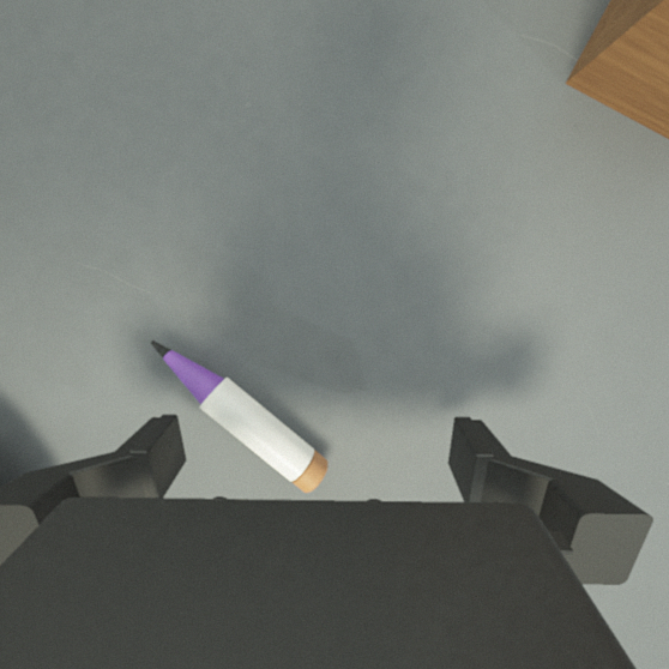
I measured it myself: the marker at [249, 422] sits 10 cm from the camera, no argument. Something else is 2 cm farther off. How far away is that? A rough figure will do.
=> Going by the figure you gave, it's 12 cm.
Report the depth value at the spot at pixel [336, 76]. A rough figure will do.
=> Depth: 9 cm.
